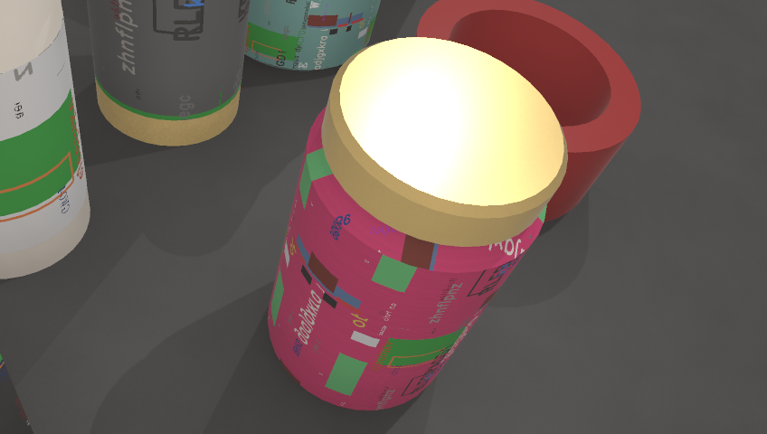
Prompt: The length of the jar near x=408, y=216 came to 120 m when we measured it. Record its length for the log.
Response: It looks closer to 120 millimetres, so I'd double-check that 120 m.

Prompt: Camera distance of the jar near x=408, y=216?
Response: 149 millimetres.

